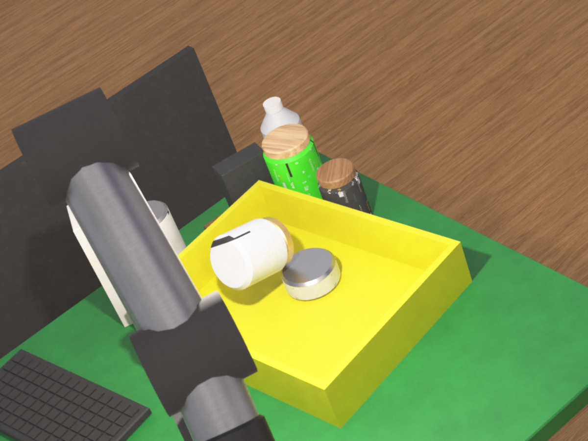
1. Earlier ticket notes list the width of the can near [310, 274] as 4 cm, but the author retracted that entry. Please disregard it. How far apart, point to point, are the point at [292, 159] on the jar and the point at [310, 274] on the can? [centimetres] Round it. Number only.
21
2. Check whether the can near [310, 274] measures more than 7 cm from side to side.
Yes
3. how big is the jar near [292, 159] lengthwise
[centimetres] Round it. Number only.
11
